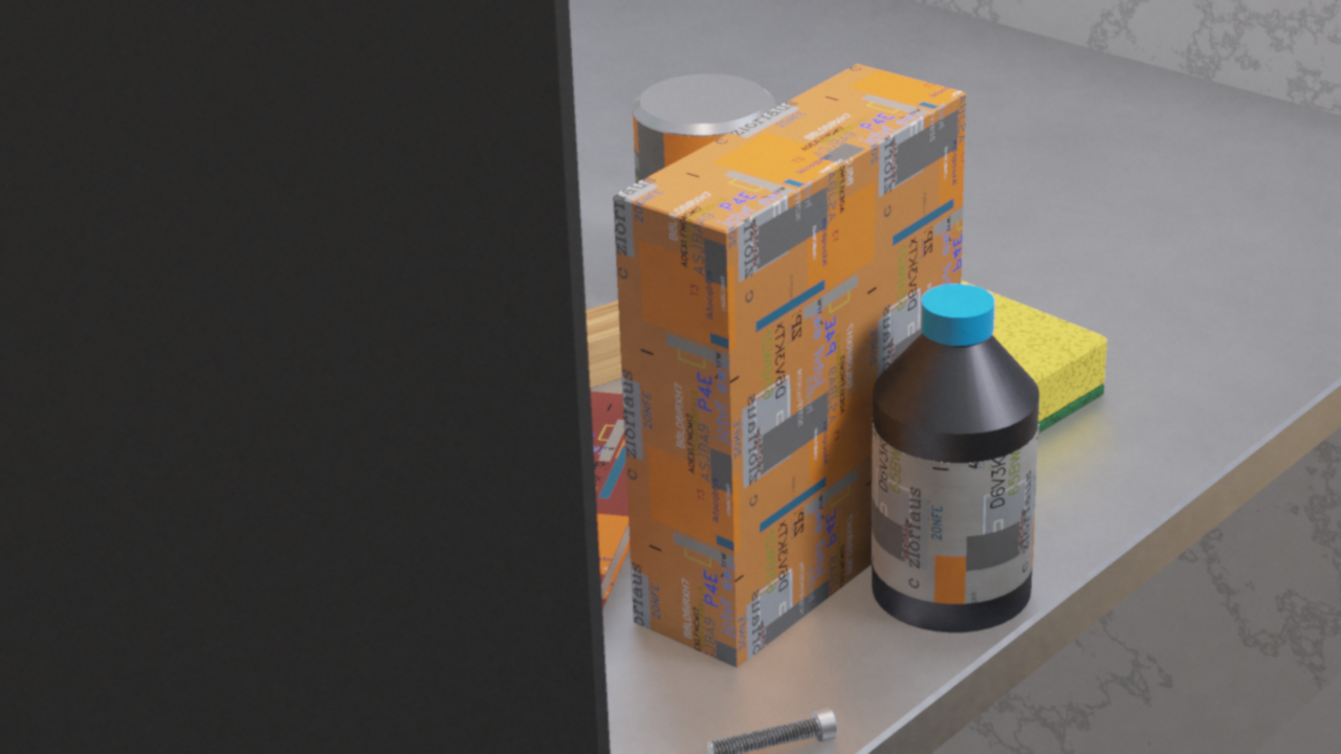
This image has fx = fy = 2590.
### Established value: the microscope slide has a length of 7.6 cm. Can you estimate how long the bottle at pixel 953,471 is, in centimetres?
about 15 cm

